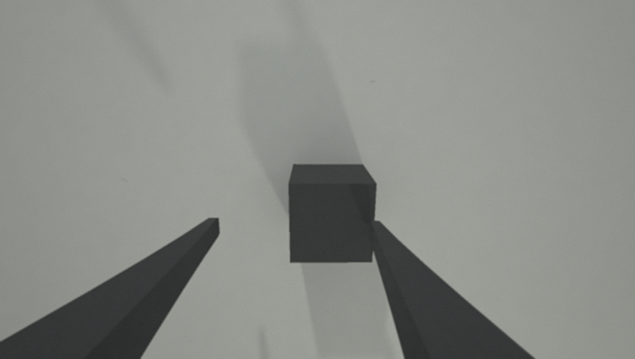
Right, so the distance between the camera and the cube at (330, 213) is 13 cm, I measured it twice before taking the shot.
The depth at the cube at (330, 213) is 13 cm.
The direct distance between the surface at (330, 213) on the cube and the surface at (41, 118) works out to 15 cm.
